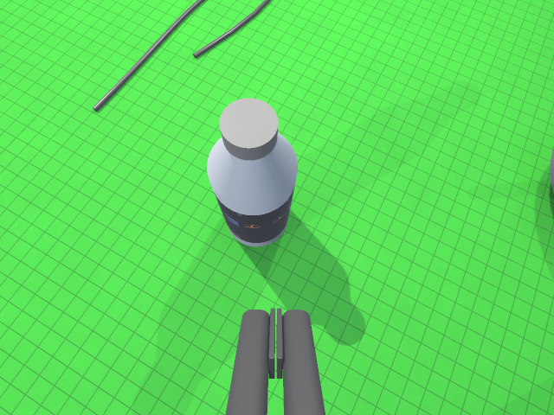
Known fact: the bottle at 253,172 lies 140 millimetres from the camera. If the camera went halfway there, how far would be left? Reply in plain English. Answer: Going by the figure you gave, it's 70 millimetres.
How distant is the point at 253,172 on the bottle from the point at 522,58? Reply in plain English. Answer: 306 millimetres
